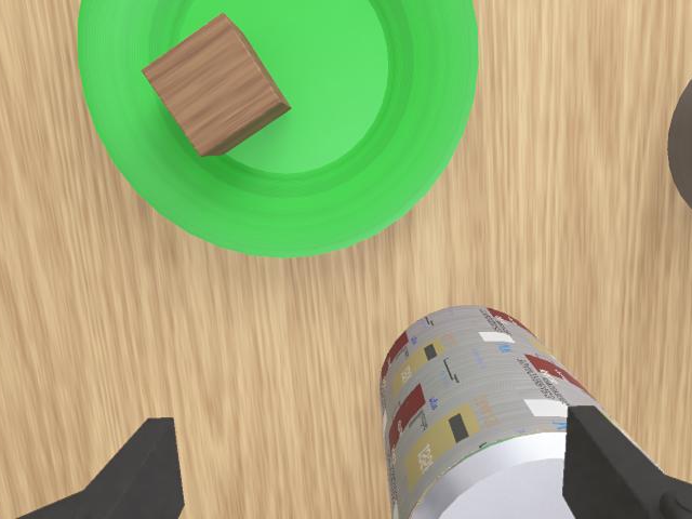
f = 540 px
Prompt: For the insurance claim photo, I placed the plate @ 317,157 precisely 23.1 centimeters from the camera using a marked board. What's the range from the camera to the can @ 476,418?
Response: 15 centimeters.

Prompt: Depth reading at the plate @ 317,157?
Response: 23.1 centimeters.

